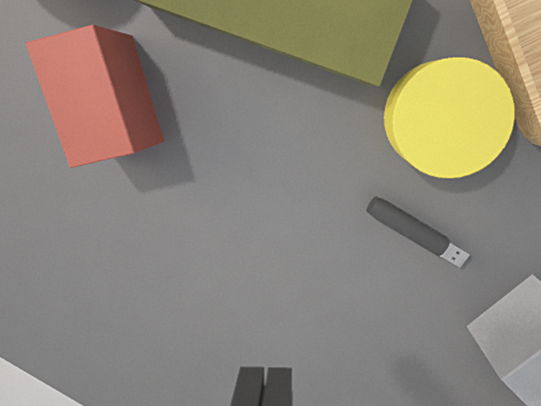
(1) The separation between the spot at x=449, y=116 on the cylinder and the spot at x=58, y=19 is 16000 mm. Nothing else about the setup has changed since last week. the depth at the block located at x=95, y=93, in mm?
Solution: 168 mm
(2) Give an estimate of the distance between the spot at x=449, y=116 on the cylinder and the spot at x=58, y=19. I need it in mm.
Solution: 16000 mm can't be right. It looks like about 182 mm.
